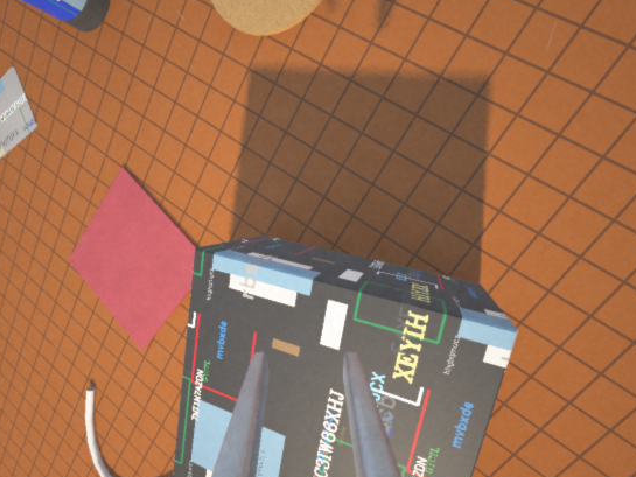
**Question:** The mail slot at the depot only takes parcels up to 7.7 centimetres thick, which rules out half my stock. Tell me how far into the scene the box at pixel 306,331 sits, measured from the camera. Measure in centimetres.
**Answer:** 12.6

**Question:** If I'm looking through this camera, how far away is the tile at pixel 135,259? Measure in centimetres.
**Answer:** 23.6

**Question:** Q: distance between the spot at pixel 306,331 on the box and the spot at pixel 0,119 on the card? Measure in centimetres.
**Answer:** 33.8

